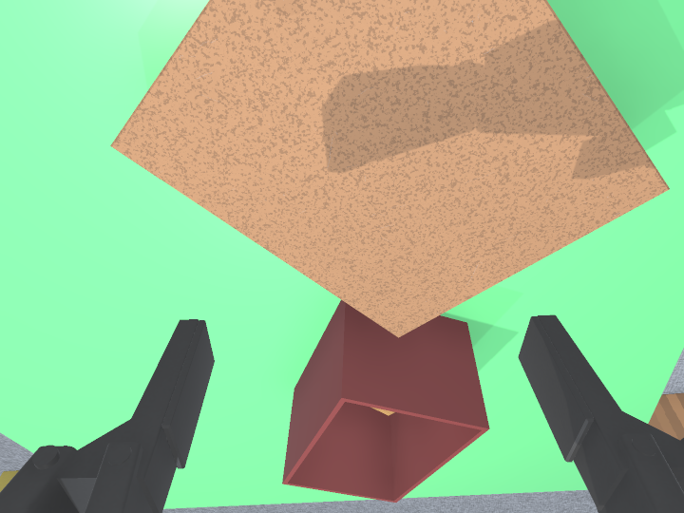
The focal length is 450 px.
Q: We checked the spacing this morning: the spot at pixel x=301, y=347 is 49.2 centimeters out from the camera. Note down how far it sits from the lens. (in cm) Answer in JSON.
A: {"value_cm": 49.2}
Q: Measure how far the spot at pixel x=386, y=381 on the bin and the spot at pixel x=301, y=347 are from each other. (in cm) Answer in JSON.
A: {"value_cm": 14.6}
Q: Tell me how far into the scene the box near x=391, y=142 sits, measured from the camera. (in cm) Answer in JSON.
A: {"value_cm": 24.7}
